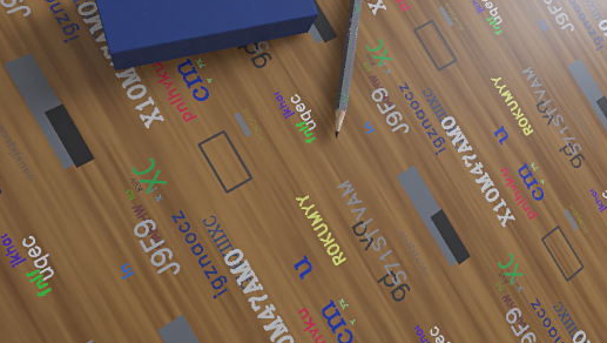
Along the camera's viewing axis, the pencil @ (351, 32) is 320mm out.
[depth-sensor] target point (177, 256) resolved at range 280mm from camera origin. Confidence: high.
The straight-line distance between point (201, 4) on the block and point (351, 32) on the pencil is 98mm.
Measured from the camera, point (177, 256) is 280mm away.
